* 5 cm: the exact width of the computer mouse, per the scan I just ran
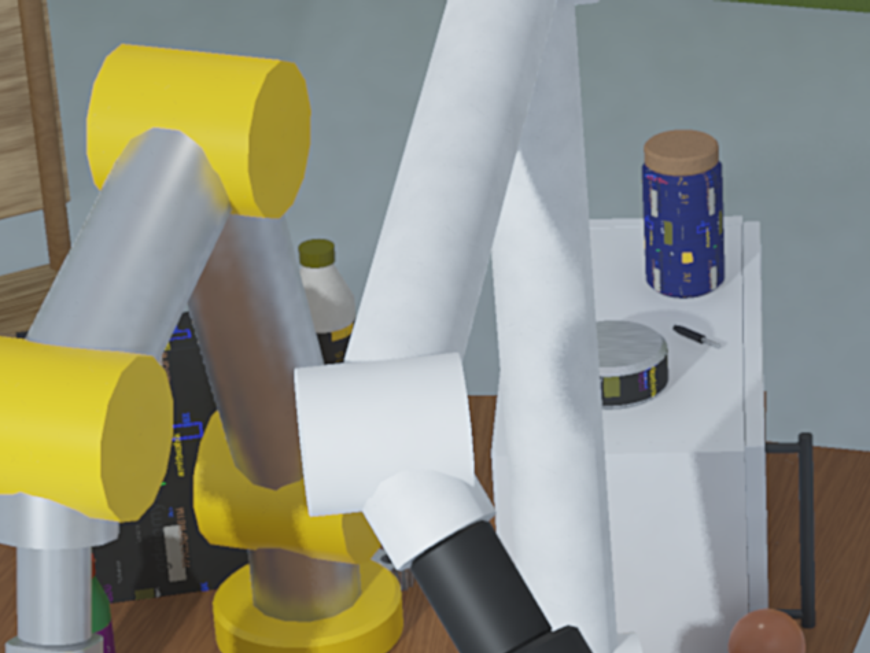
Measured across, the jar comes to 6 cm.
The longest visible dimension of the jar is 13 cm.
